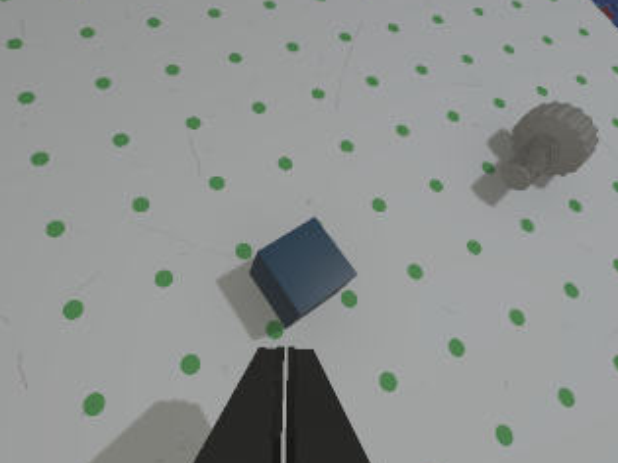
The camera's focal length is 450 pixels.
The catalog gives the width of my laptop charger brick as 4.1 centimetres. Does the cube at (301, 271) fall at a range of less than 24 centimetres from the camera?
yes

